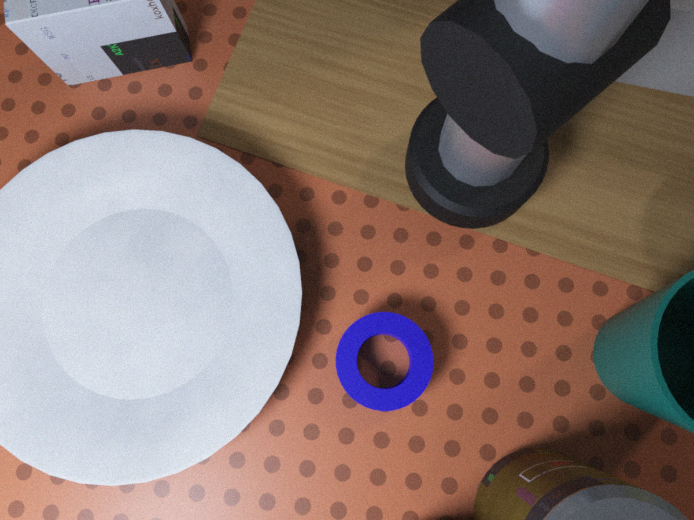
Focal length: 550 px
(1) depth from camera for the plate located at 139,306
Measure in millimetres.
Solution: 343
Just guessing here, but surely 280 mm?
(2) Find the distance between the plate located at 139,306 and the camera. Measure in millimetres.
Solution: 343
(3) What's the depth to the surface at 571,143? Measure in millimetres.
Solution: 360
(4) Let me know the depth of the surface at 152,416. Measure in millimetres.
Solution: 326
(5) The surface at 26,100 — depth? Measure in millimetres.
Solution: 376
